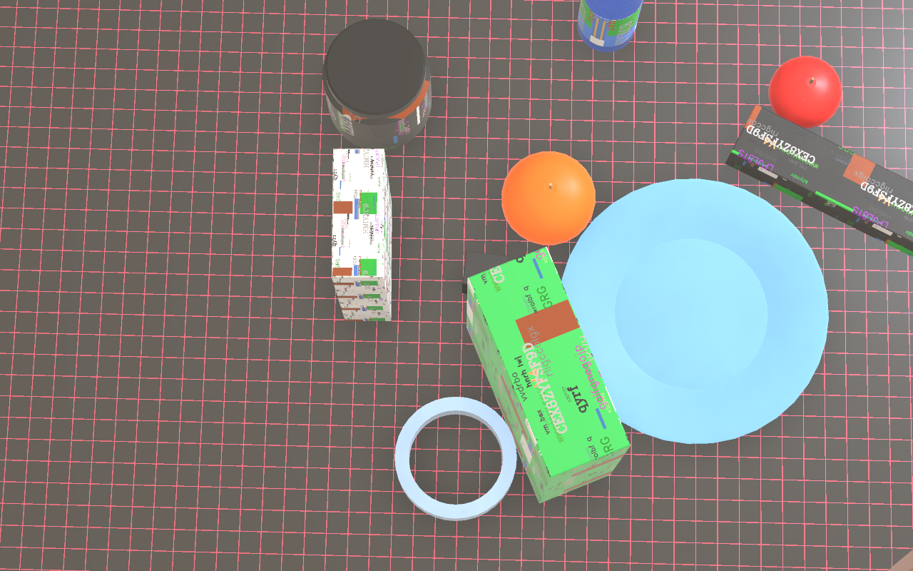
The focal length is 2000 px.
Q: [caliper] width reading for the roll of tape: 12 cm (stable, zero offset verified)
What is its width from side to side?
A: 12 cm
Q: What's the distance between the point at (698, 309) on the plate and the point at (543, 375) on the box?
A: 31 cm
